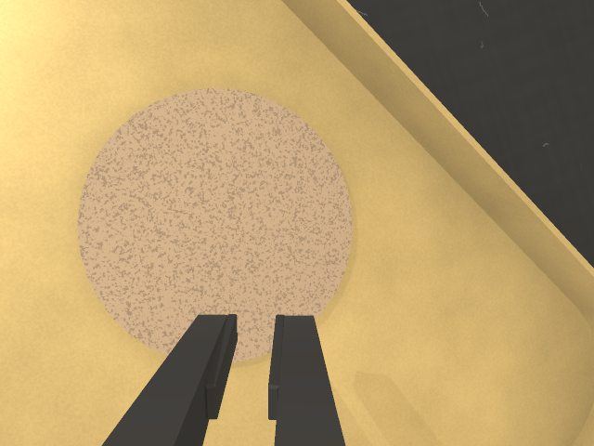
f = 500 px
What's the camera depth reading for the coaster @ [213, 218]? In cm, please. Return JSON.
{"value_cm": 15.6}
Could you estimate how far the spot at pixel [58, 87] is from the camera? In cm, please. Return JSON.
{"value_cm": 14.6}
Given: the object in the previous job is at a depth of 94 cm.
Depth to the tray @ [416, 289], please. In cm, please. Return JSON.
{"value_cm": 18.3}
